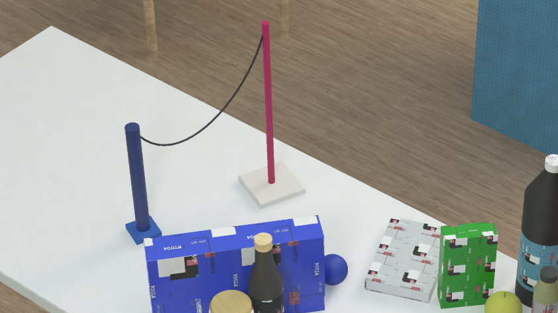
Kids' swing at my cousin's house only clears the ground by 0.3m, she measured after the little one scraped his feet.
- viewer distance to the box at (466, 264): 2.8m
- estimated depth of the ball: 2.8m
